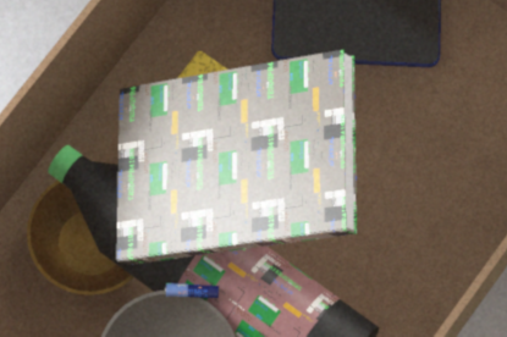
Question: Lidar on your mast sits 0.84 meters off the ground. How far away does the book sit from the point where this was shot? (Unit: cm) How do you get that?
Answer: Physical size ≈ 15.4 cm
Edge pixels: (224, 70), (248, 248)
Size in pixels = √((248 - 224)² + (248 - 70)²) = 180 px
Focal length ≈ 2650 px
Depth = focal length · physical size / size in pixels = 2650 · 15.4 / 180 = 226.7 cm
